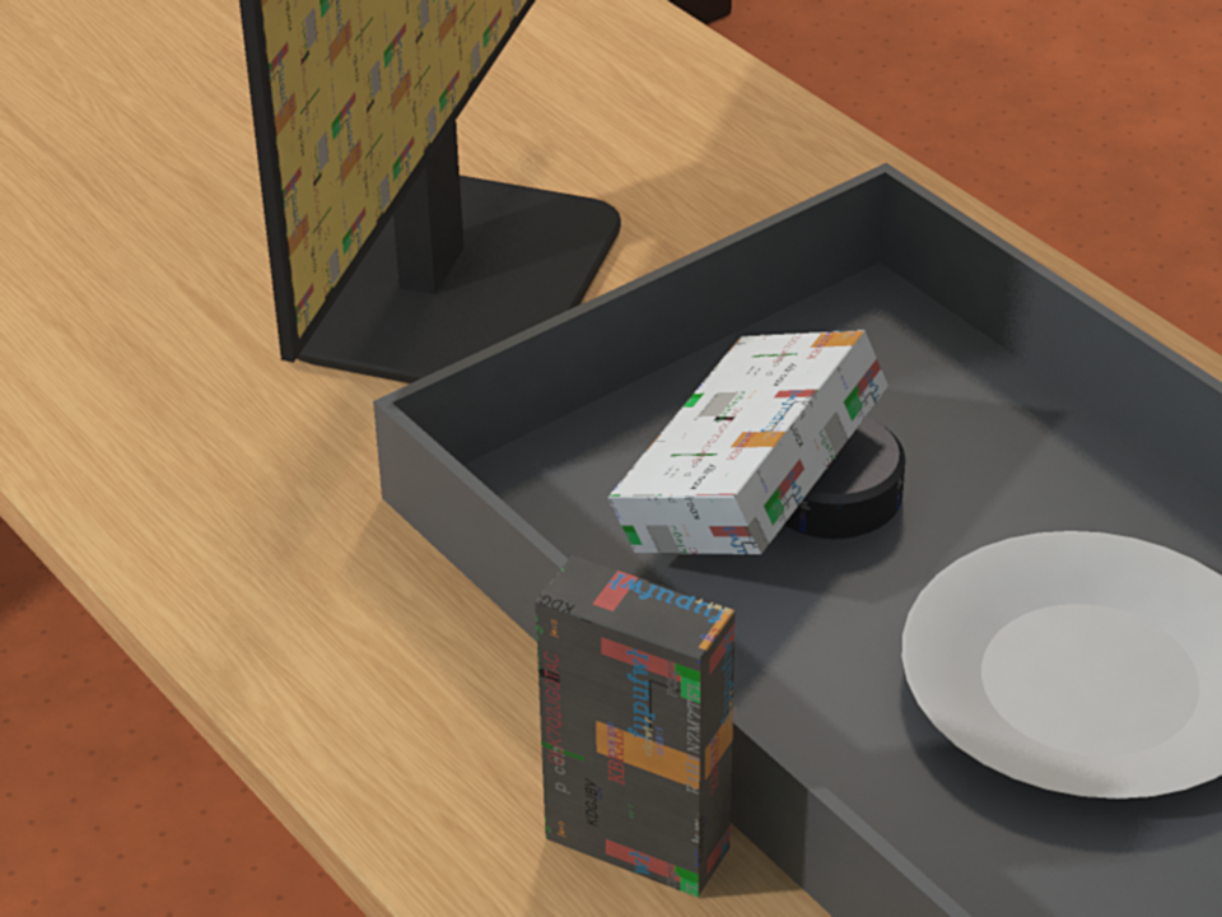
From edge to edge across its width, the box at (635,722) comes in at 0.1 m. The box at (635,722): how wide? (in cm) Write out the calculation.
Real span = 10.0 cm (as stated)
There's nothing to calculate: the width is 10.0 cm.
